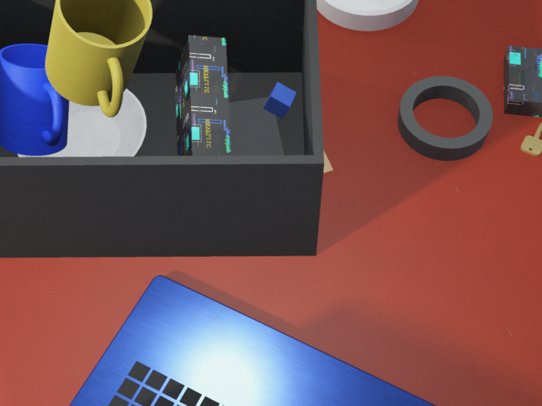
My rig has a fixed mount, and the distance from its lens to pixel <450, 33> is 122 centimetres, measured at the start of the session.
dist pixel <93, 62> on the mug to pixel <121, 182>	13 centimetres
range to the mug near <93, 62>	89 centimetres
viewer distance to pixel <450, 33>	122 centimetres
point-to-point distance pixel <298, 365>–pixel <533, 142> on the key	45 centimetres
